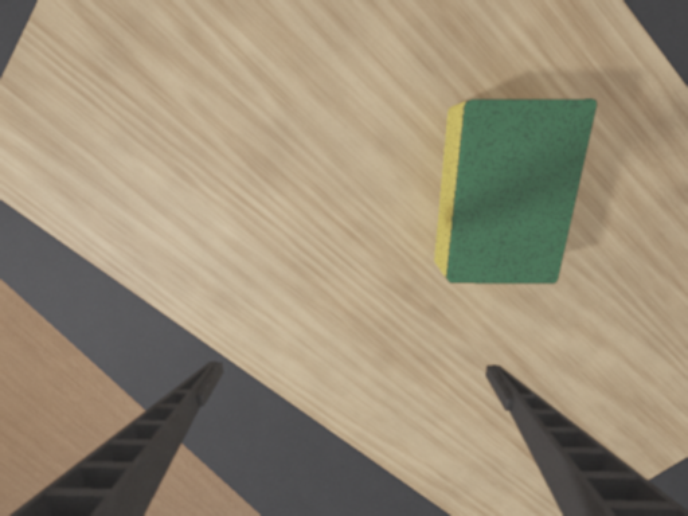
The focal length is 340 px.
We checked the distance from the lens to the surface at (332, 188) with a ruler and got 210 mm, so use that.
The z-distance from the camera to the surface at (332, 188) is 210 mm.
